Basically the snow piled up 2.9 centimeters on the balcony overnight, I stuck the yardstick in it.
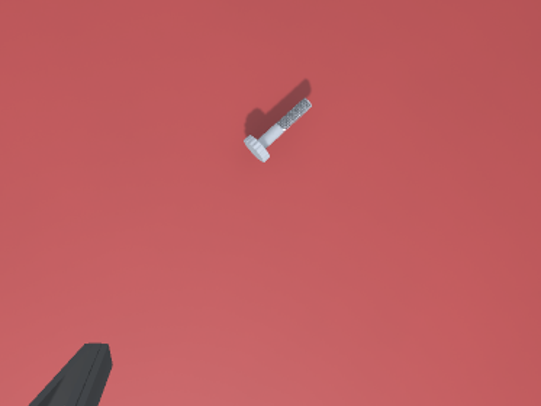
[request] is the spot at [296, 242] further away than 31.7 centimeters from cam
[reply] No
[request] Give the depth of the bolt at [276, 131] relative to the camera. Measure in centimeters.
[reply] 20.9 centimeters
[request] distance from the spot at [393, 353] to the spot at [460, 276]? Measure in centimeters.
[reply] 4.3 centimeters
